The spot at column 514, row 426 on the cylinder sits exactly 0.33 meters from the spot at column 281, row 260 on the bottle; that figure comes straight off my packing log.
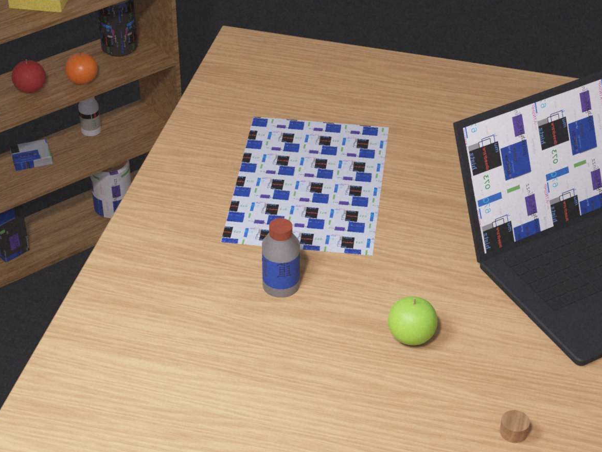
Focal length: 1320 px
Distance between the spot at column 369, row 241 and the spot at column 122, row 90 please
It comes to 1.51 meters.

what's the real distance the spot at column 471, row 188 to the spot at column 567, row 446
I get 0.34 meters.

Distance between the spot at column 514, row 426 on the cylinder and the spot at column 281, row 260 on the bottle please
According to the information above, 0.33 meters.

